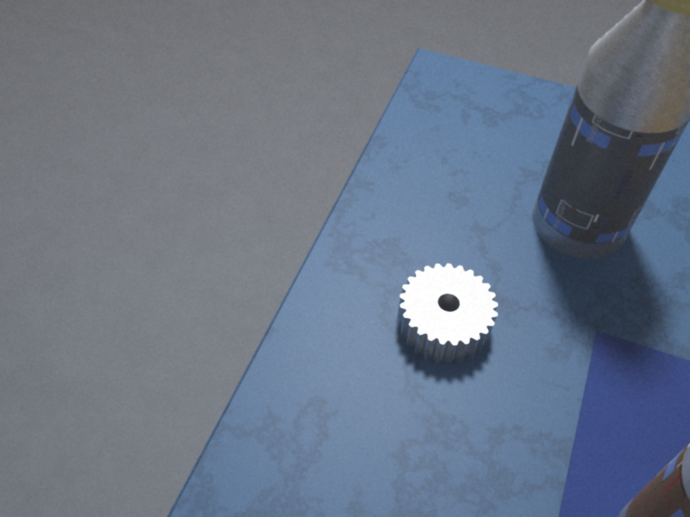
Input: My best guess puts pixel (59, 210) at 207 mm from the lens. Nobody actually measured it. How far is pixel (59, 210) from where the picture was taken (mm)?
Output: 1620 mm
